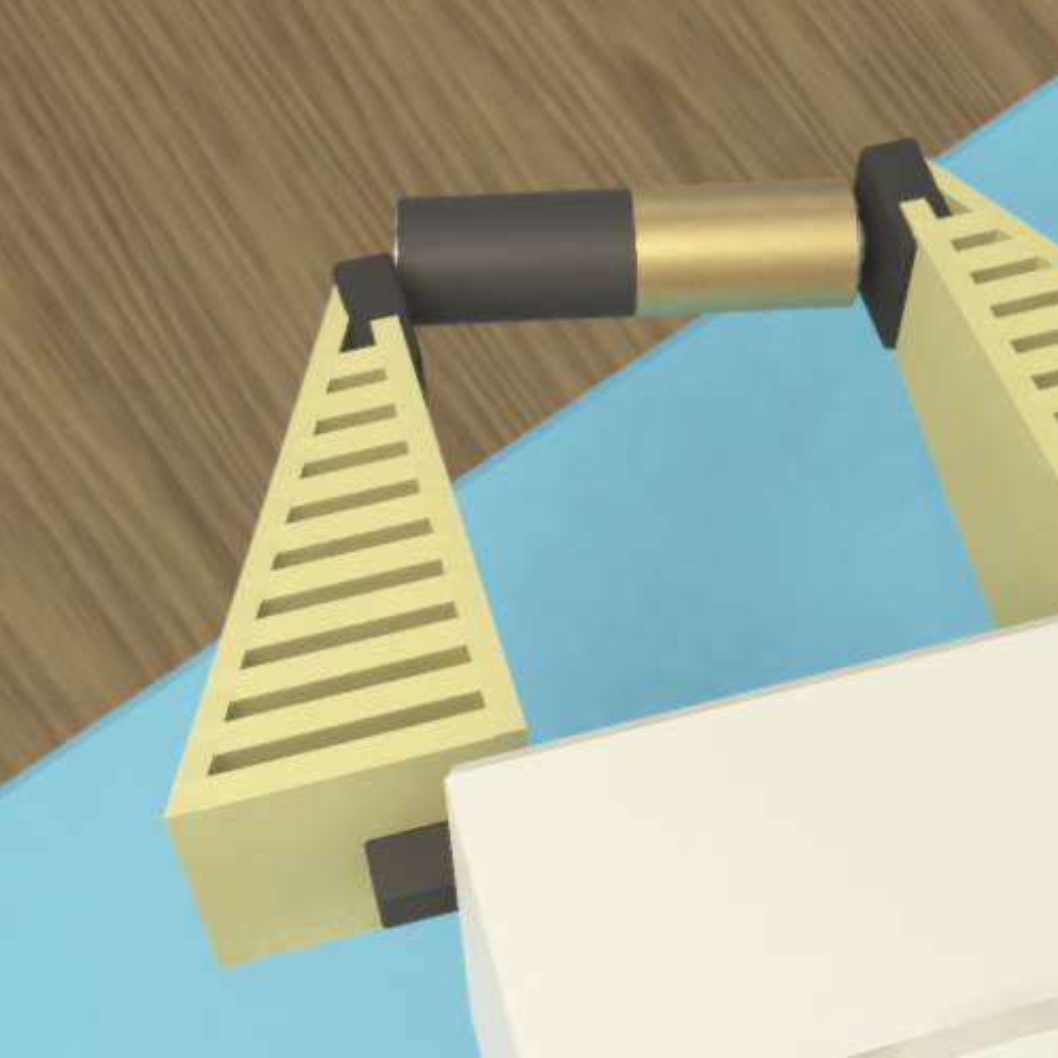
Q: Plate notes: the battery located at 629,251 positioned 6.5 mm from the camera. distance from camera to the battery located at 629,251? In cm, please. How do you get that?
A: 6.5 mm can't be right, so I'll go by the picture.
Physical span ~ 5.0 cm
Edge pixels: (396, 262), (865, 241)
Span in pixels = sqrt((865 - 396)**2 + (262 - 241)**2) = 469 px
Focal length ~ 2180 px
Depth = focal length * physical span / span in pixels = 2180 * 5.0 / 469 = 23.2 cm
